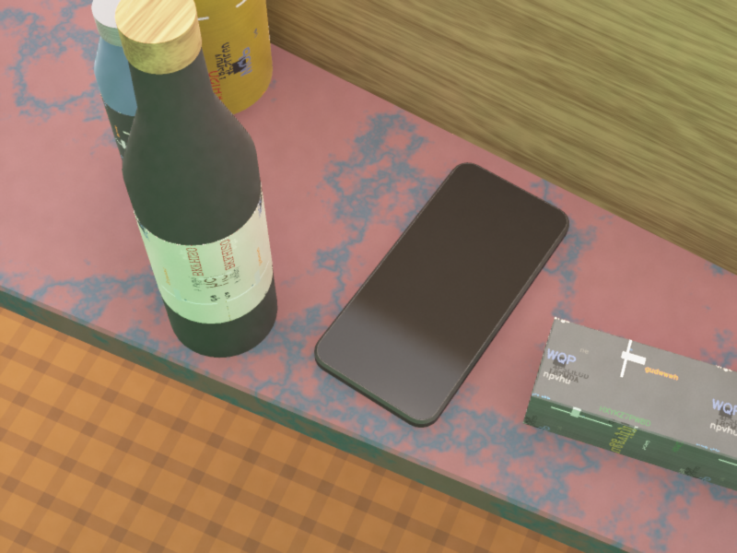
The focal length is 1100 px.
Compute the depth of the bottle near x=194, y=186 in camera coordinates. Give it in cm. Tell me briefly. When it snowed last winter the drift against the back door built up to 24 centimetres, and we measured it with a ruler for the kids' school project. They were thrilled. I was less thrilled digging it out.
Close to 46.3 centimetres.
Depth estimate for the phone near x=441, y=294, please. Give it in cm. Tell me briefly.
Approximately 60.3 centimetres.
